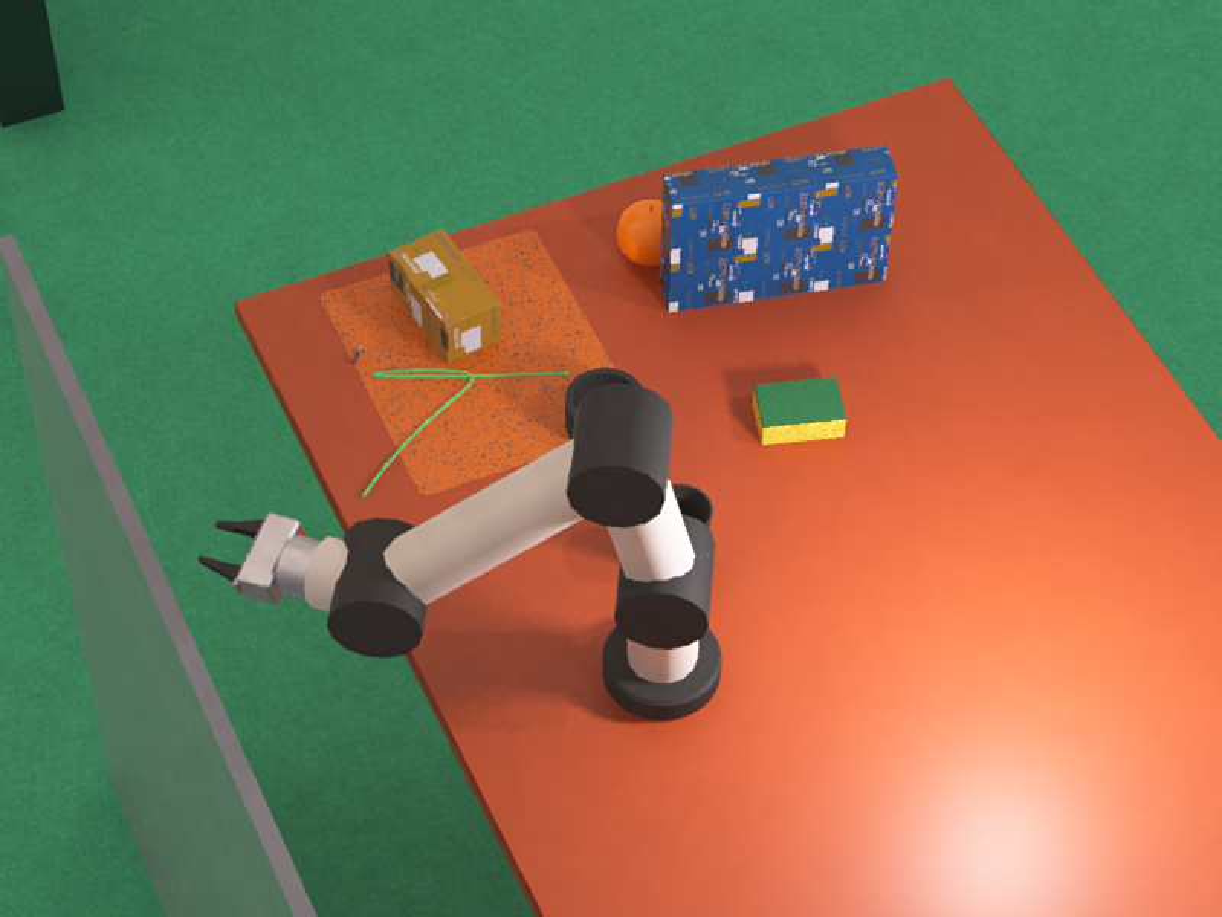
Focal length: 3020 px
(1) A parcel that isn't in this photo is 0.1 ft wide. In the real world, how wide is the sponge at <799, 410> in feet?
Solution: 0.2 ft
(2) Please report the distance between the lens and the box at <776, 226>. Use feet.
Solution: 11.8 ft
